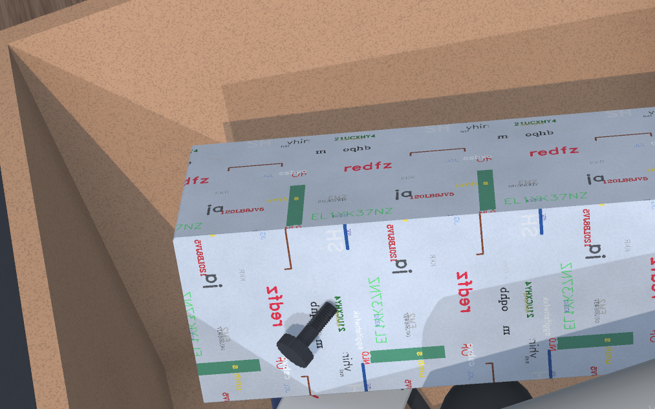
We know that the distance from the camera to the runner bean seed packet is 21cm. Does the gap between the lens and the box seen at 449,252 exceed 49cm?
yes
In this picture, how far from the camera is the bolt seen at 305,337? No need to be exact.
approx. 67cm
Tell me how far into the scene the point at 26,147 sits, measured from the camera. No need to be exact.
approx. 69cm
